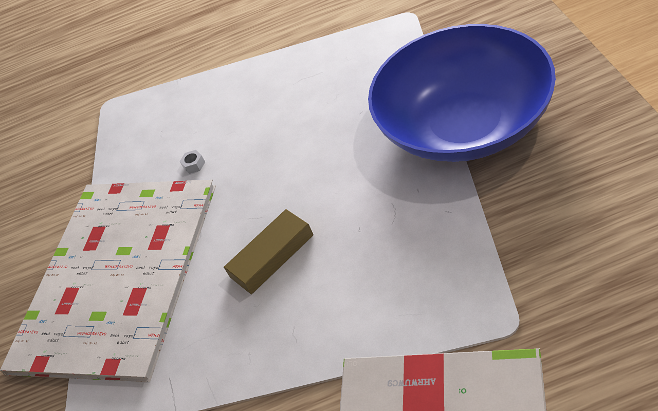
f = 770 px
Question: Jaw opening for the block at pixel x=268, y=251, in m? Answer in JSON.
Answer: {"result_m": 0.032}

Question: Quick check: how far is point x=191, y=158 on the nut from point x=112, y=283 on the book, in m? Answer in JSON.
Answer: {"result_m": 0.149}

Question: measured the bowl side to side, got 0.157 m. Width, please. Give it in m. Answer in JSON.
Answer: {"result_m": 0.157}

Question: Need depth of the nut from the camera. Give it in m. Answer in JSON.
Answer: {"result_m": 0.753}

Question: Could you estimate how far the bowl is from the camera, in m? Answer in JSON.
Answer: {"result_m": 0.715}

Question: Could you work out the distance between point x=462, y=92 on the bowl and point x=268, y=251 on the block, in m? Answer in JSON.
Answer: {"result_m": 0.237}

